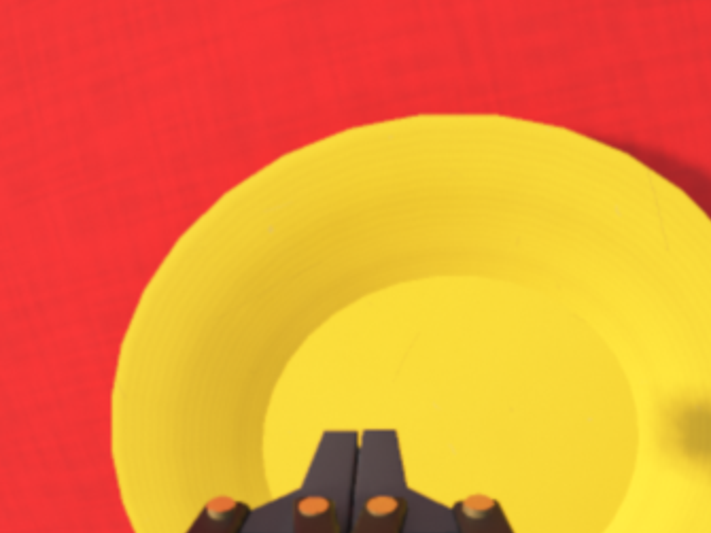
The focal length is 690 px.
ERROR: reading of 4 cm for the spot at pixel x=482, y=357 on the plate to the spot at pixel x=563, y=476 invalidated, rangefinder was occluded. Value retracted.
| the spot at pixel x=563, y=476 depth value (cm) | 19 |
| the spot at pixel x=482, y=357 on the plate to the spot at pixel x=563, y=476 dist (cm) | 5 |
